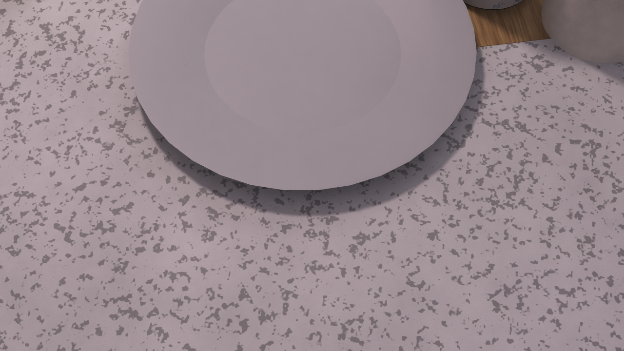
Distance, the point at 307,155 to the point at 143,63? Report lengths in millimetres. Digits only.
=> 145
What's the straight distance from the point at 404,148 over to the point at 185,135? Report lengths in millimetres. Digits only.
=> 155
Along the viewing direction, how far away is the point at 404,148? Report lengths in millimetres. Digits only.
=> 611
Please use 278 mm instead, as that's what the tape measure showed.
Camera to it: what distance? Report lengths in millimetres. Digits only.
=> 278
